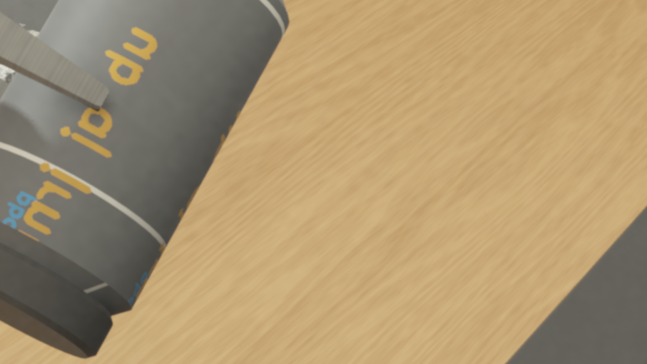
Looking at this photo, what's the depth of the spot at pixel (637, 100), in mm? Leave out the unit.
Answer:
3079
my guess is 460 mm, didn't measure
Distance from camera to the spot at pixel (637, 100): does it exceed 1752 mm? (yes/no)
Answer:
Yes
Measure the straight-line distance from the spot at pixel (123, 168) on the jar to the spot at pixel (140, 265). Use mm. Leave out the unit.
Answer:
32
